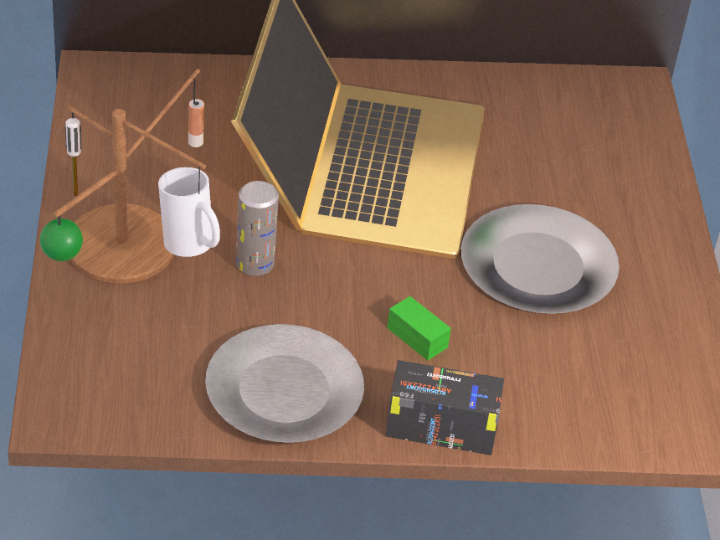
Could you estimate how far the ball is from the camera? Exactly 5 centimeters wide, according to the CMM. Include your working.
Real span = 5.0 cm (given)
Edges: (40, 239), (82, 239)
Apparent span = 82 − 40 = 42 px
Focal length ≈ 1830 px
Distance from the camera = focal length × real span / apparent span = 1830 × 5.0 / 42 = 217.9 cm
